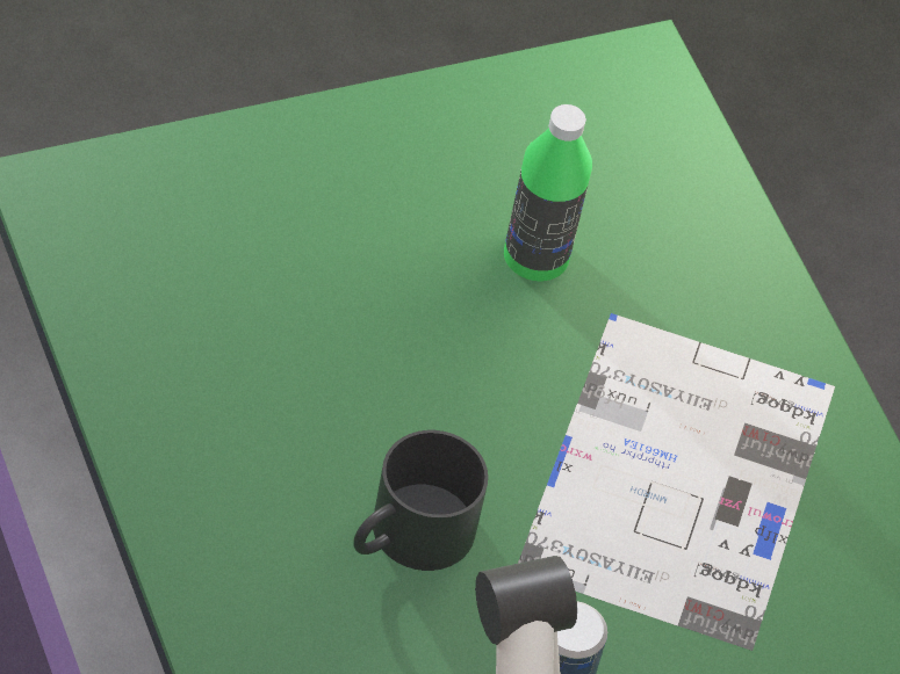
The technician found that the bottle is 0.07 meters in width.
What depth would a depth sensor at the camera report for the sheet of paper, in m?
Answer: 3.27
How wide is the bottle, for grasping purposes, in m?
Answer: 0.07
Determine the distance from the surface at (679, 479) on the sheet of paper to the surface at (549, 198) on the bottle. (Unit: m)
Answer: 0.32
